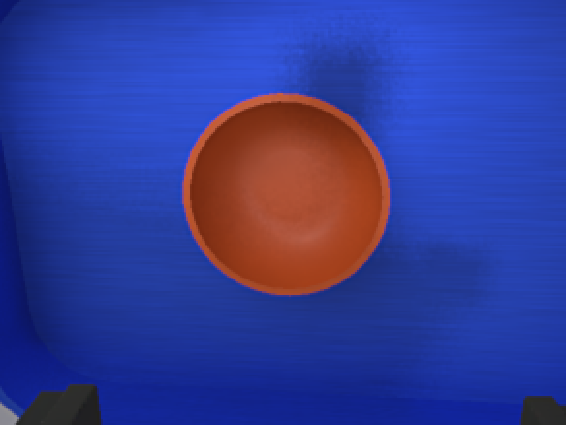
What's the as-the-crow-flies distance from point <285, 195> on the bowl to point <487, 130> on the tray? Roughly 0.093 meters.
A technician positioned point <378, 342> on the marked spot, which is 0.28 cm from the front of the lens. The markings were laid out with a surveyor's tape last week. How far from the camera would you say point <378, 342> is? It looks closer to 0.28 meters, so I'd double-check that 0.28 cm.
